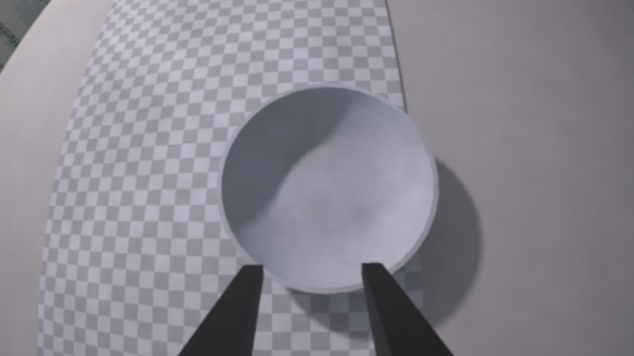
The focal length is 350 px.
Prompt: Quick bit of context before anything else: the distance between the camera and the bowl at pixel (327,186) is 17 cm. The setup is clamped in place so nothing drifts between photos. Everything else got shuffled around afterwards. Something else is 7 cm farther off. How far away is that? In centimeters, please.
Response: 24

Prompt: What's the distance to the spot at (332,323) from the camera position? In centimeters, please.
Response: 15.1

